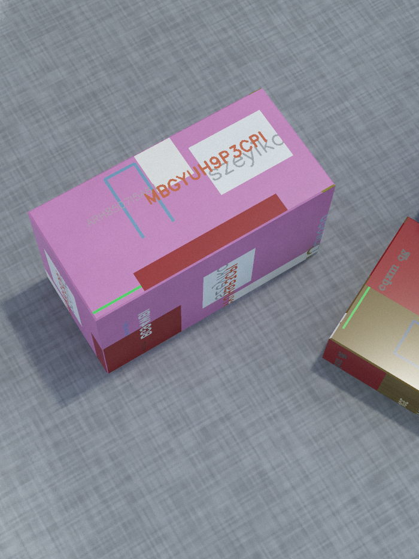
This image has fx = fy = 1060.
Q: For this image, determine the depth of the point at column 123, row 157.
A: around 612 mm
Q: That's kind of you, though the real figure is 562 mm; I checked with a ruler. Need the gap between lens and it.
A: 562 mm
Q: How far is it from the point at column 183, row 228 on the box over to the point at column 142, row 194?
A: around 25 mm
